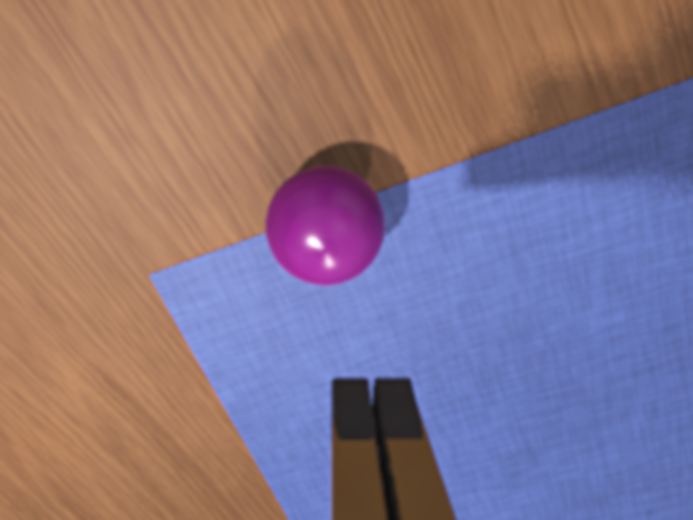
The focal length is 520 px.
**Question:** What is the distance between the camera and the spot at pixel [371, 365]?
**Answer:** around 238mm

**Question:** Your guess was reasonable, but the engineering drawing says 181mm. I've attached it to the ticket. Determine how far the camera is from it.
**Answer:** 181mm

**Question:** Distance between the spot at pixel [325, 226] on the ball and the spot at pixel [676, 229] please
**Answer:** around 113mm

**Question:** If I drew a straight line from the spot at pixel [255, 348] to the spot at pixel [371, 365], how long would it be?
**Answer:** around 40mm

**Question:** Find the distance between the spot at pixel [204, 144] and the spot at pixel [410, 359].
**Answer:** around 98mm

